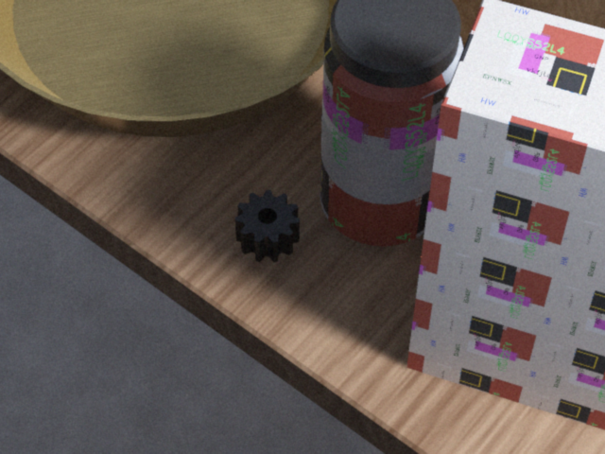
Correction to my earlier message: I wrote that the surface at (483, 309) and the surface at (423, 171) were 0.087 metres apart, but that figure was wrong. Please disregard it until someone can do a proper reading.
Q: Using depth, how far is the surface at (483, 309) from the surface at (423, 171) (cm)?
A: Around 8.9 centimeters
